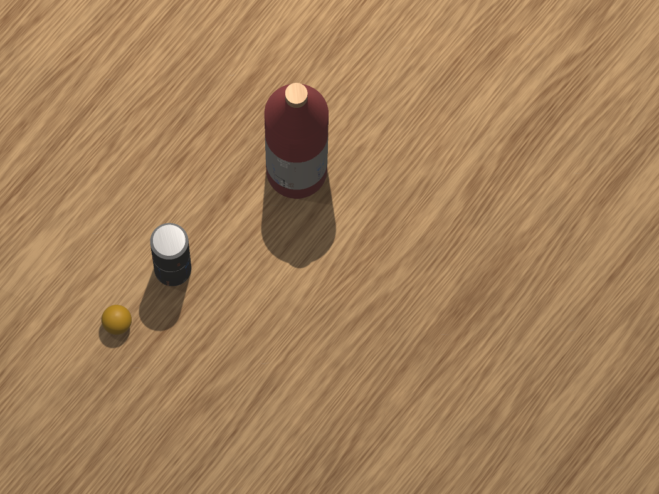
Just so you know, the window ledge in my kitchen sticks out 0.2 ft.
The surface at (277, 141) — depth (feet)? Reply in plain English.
The camera is separated from the surface at (277, 141) by 14.1 ft.
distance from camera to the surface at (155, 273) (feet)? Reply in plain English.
The camera sees the surface at (155, 273) at a depth of 14.5 ft.
